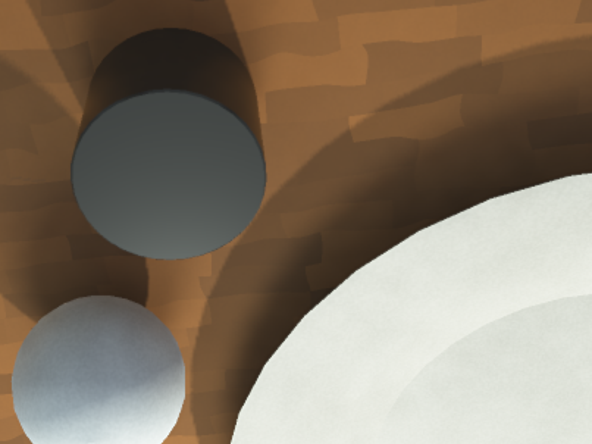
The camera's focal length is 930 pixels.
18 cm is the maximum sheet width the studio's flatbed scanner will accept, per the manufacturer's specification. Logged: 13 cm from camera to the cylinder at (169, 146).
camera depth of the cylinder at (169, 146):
13 cm.
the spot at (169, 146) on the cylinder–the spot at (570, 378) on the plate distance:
10 cm.
